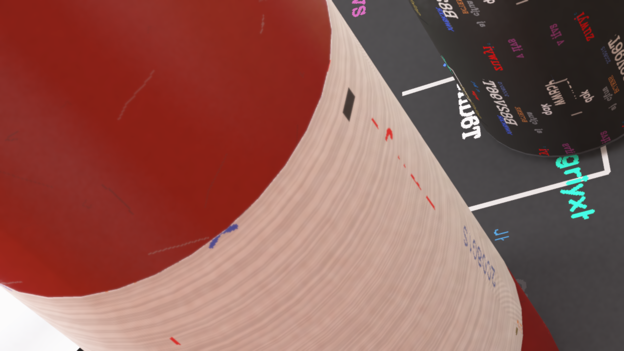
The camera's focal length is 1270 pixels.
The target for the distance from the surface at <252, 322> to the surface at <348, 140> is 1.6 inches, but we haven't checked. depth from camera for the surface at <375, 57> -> The surface at <375, 57> is at a depth of 17.7 inches.
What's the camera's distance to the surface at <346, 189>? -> The camera sees the surface at <346, 189> at a depth of 9.5 inches.
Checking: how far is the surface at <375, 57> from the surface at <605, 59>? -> The straight-line distance between the surface at <375, 57> and the surface at <605, 59> is 4.4 inches.
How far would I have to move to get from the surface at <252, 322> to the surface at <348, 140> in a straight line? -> The segment joining the surface at <252, 322> and the surface at <348, 140> has a length of 1.5 inches.
